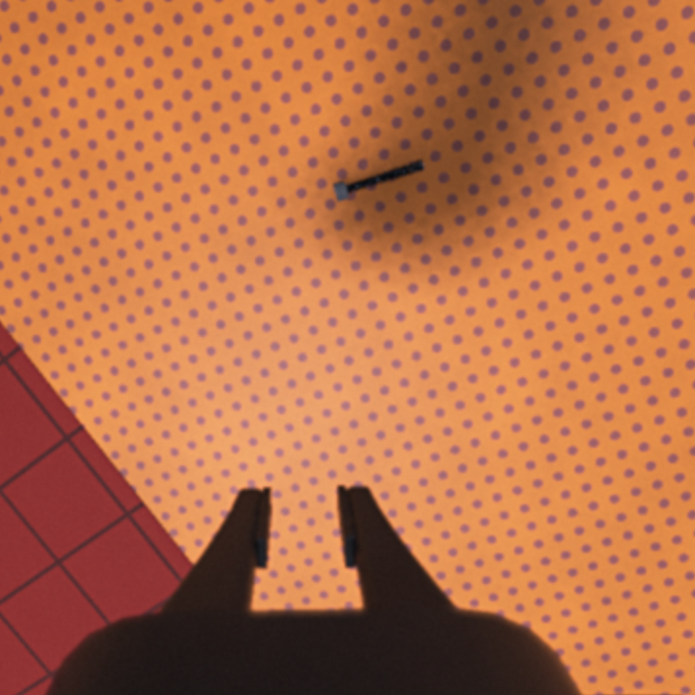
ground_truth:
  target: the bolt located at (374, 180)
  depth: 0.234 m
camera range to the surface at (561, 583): 0.27 m
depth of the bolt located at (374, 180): 0.234 m
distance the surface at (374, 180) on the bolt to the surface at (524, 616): 0.207 m
